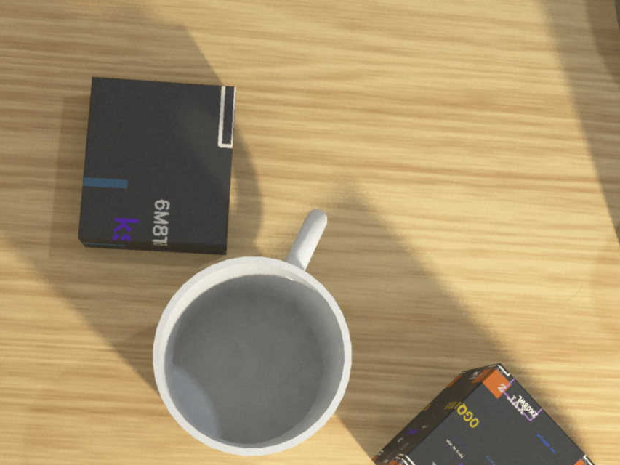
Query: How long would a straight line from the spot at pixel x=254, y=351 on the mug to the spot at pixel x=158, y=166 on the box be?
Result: Roughly 0.107 m.
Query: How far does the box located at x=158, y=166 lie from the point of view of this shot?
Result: That's 0.517 m.
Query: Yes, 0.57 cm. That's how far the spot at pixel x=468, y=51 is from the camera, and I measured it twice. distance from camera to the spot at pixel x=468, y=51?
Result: 0.57 cm can't be right. It looks like about 0.573 m.
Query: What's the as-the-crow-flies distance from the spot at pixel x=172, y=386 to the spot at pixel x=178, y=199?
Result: About 0.093 m.
